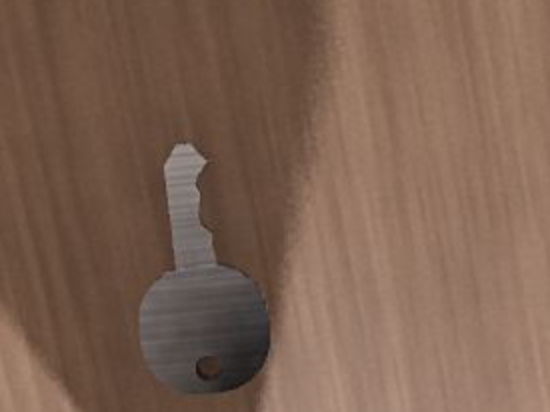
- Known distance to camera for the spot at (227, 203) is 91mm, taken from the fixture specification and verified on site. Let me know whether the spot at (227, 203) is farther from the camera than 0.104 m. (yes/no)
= no
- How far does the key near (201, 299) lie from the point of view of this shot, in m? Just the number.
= 0.09
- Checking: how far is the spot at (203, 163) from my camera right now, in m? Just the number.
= 0.089
